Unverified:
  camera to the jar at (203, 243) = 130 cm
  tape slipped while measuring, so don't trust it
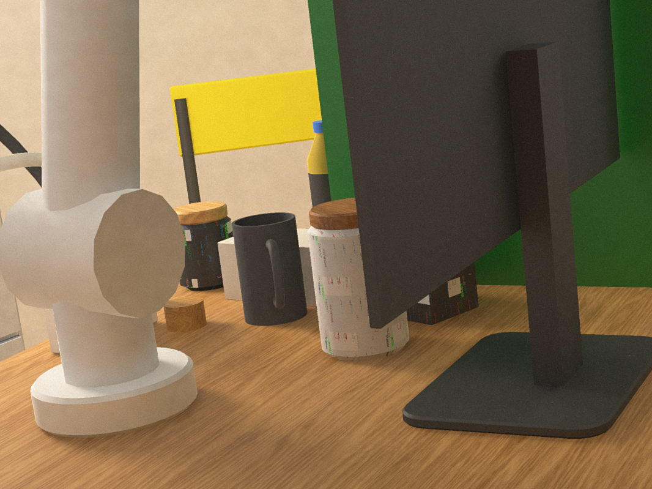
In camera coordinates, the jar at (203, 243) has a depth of 146.2 cm.
